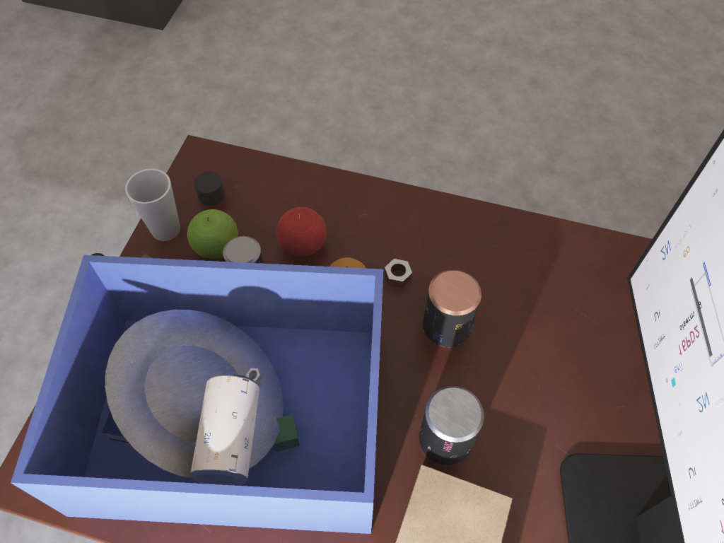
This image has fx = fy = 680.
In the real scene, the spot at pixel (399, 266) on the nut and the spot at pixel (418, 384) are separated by 19.7 cm, point to point.
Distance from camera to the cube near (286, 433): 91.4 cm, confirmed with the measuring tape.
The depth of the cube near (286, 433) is 91.4 cm.
